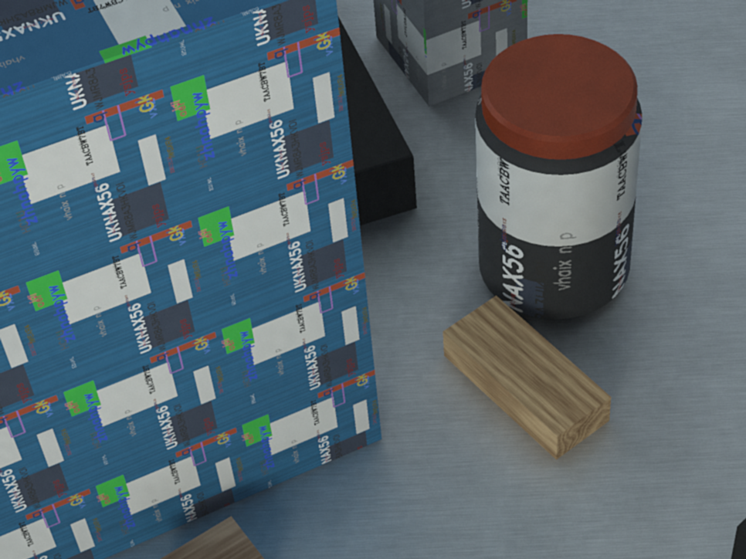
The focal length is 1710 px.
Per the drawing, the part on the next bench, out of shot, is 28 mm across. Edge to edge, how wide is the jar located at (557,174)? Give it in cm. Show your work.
Distance ≈ 81.5 cm
Endpoints: (476, 172), (636, 180)
Apparent span = sqrt((636 - 476)^2 + (180 - 172)^2) = 160 px
Real span = distance * apparent span / focal length = 81.5 * 160 / 1710 = 7.6 cm
